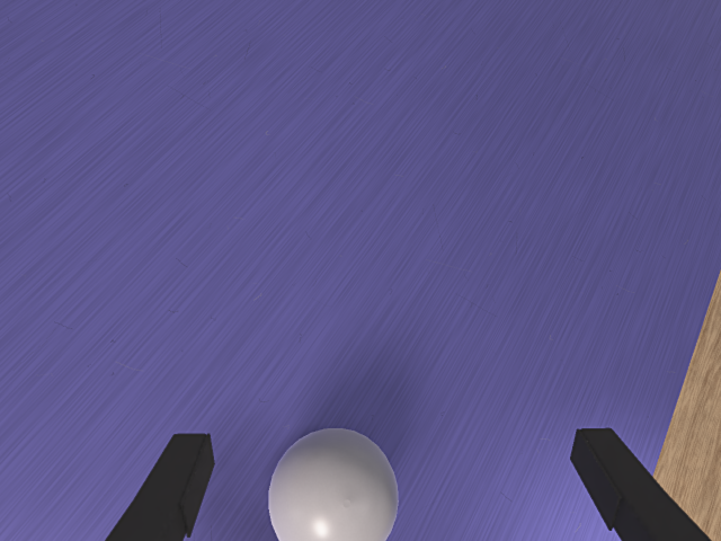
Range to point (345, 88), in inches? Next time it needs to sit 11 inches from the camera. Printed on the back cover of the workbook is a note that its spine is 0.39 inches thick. about 13 inches
